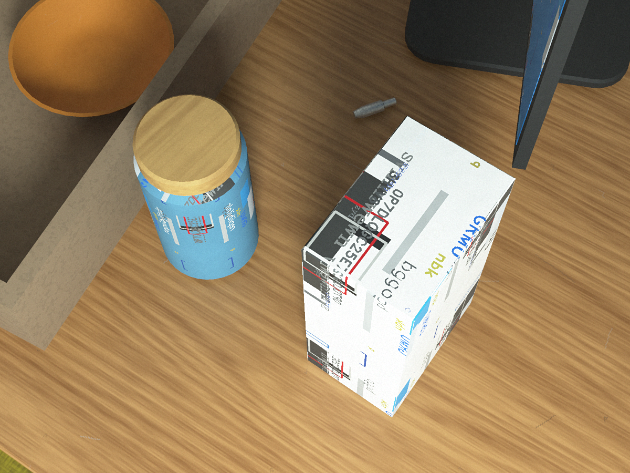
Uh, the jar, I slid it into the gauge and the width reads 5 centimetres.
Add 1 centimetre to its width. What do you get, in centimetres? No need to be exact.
6

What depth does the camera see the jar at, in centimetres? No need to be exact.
42

